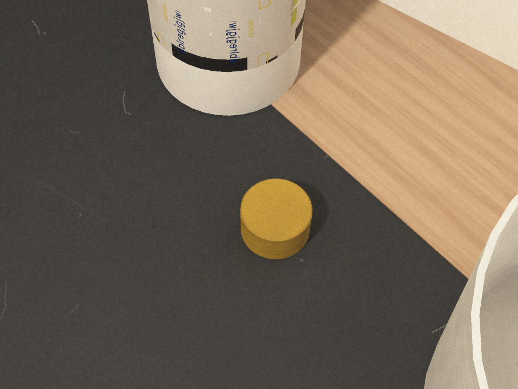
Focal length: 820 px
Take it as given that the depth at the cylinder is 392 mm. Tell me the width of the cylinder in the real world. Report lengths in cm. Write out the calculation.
Distance from the camera = 39.2 cm (from the question)
Edge pixels: (240, 219), (311, 219)
Span in the image = 311 − 240 = 71 px
Real span = distance from the camera × span in the image ÷ focal length = 39.2 × 71 ÷ 820 = 3.4 cm
